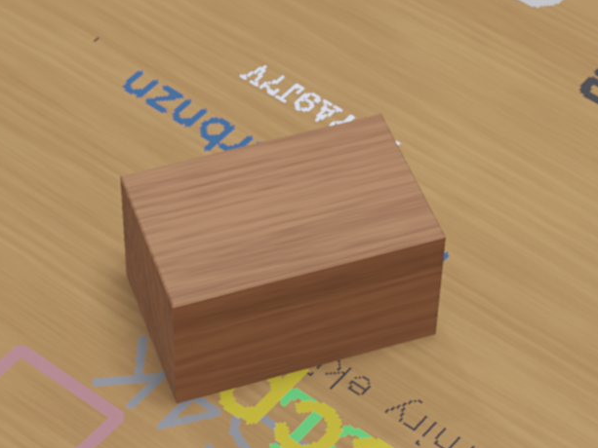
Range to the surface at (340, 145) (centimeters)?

40 cm

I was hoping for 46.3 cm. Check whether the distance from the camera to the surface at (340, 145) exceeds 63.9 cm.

no

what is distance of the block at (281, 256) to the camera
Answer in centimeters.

38.3 cm

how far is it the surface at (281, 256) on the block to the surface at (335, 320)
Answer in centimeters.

1.9 cm

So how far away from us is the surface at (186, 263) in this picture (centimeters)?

38.1 cm

